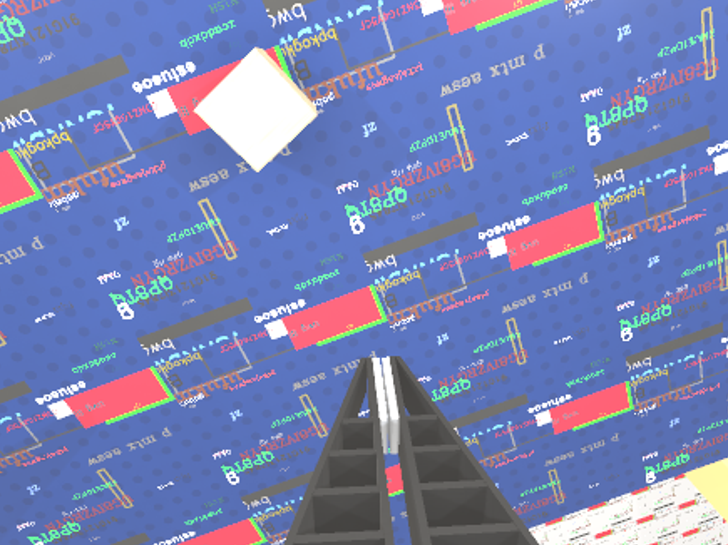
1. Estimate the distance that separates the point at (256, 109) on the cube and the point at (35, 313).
around 19.3 centimeters
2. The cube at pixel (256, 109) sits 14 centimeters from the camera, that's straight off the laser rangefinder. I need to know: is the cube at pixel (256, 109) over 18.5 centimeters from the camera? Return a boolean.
false
